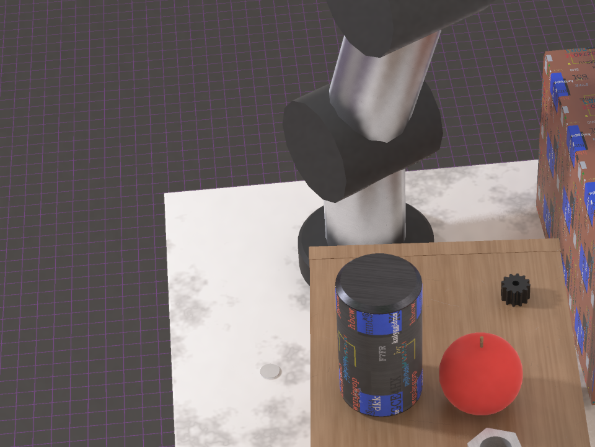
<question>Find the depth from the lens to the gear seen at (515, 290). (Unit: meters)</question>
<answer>Its depth is about 1.53 meters.</answer>
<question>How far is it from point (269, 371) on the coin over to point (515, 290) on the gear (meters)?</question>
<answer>The distance is about 0.32 meters.</answer>
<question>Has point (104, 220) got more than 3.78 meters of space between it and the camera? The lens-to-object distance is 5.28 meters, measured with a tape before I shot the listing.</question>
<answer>Yes.</answer>
